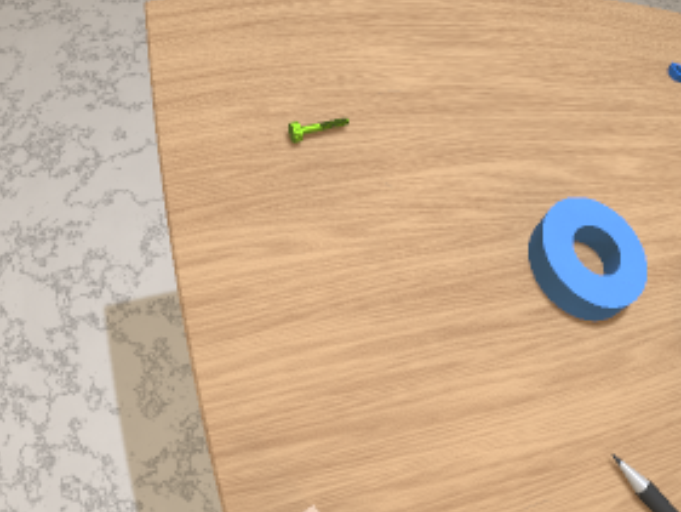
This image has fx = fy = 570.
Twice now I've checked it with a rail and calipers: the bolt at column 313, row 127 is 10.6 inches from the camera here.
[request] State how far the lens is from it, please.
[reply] That's 10.6 inches.
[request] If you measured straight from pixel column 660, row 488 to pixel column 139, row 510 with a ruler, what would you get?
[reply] I get 26.4 inches.
